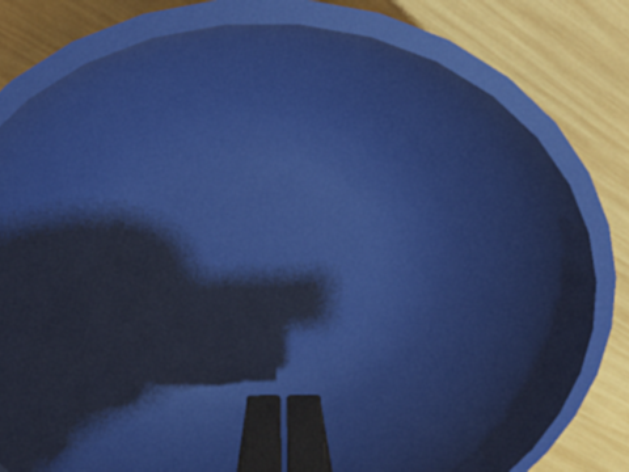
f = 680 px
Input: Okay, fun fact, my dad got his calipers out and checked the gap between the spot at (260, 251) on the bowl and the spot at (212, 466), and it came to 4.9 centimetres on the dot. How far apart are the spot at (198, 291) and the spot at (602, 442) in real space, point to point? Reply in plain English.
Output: I get 10.9 centimetres.
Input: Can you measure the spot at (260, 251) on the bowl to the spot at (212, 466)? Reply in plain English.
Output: Straight line: 4.9 centimetres.
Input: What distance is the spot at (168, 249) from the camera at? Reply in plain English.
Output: That's 13.3 centimetres.
